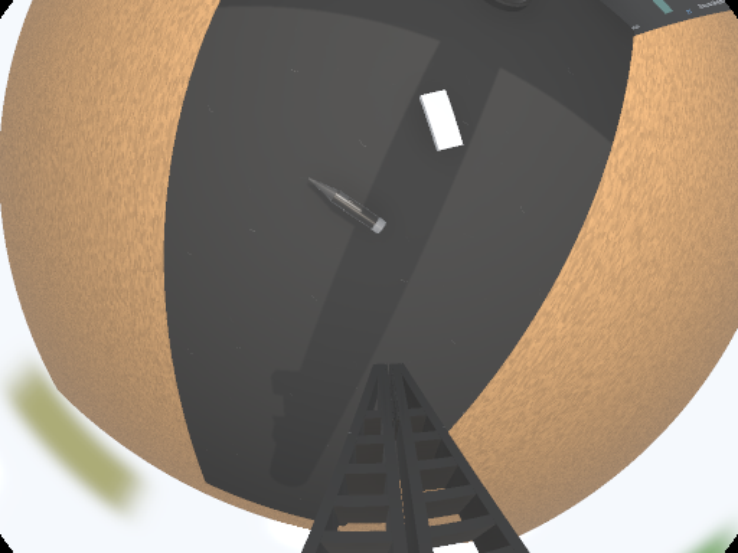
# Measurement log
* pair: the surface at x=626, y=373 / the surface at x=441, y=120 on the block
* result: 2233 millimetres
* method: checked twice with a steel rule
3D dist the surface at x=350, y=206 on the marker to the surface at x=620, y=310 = 1681 millimetres
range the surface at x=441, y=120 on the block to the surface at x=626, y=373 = 2233 millimetres
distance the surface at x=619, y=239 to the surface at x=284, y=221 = 1487 millimetres
